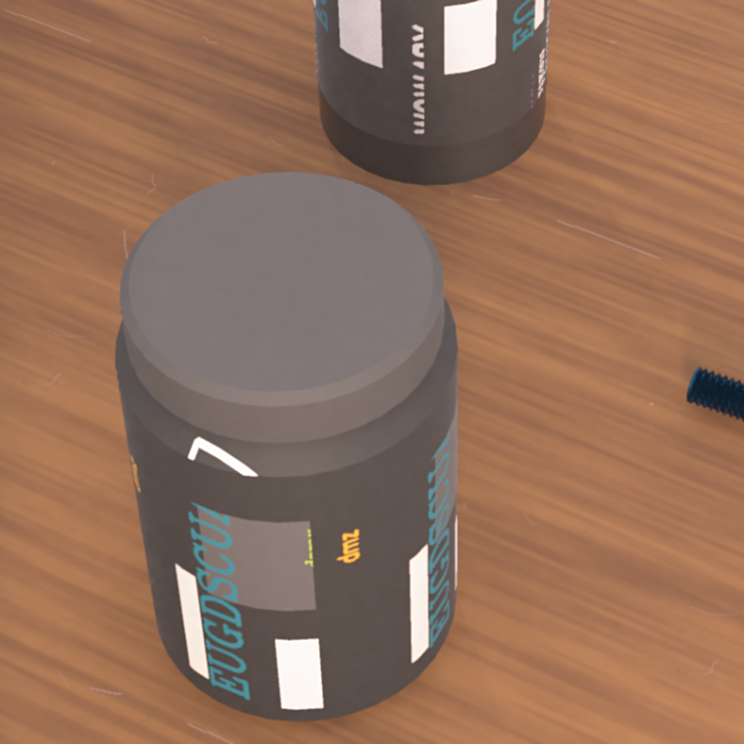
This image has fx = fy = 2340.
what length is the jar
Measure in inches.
4.9 inches
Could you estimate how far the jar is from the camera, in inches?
18.1 inches
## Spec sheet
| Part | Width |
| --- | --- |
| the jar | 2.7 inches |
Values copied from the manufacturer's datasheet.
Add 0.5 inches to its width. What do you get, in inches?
3.2 inches
